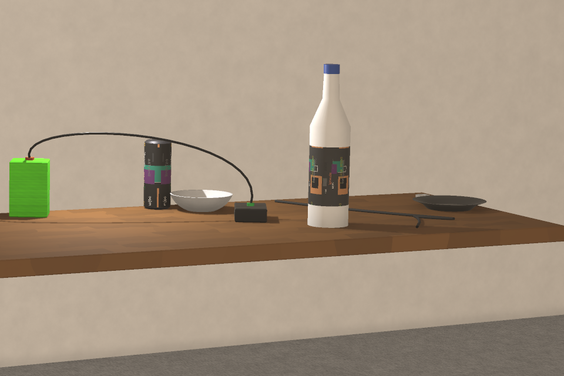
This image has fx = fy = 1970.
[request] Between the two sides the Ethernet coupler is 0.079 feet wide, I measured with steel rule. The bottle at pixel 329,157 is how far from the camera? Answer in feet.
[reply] 11.9 feet
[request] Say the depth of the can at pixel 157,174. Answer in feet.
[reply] 12.6 feet
